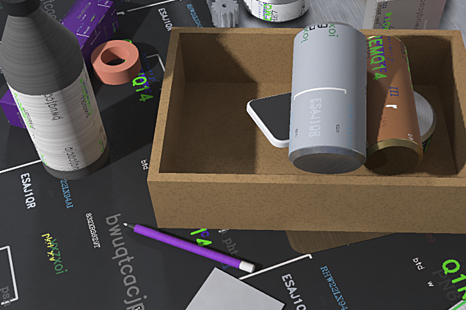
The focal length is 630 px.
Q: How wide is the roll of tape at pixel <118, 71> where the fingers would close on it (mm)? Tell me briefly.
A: Looks like 53 mm.
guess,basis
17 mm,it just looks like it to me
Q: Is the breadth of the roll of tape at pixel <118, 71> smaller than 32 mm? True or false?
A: False
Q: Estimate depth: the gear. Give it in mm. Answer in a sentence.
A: That's 756 mm.
